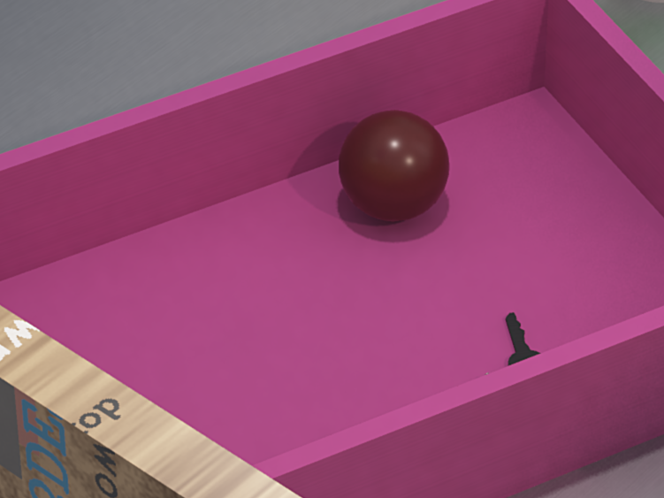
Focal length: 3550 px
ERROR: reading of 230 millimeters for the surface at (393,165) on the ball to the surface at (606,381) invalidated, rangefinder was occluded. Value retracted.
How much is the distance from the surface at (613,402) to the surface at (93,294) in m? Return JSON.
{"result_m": 0.28}
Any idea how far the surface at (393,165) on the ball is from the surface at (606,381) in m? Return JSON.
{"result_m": 0.18}
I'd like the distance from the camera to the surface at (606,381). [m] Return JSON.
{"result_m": 1.66}
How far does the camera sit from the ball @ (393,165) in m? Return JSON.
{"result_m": 1.78}
